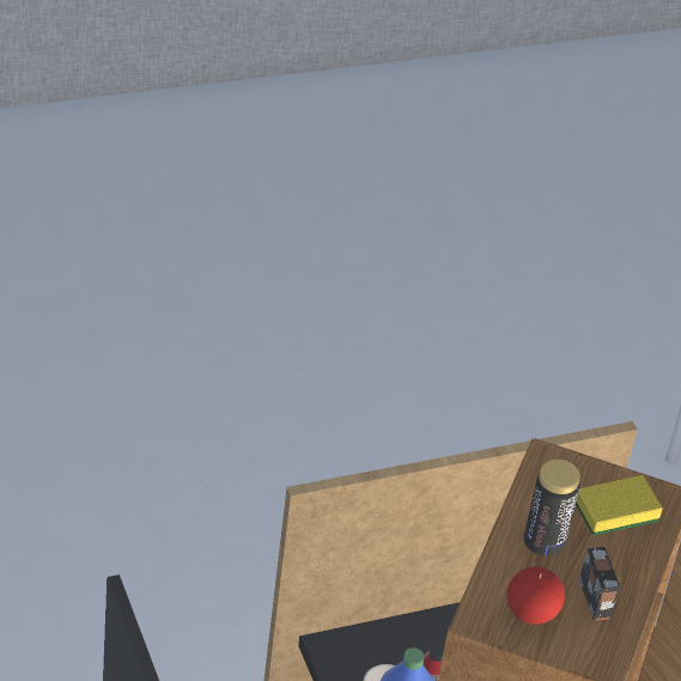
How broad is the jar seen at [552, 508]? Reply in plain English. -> roughly 0.06 metres
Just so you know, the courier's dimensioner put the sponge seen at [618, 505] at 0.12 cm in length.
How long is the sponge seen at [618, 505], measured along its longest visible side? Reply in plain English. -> I think there's been a mix-up: it looks like 0.12 metres, not 0.12 cm.
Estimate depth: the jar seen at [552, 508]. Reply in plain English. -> Estimated at 3.66 metres.
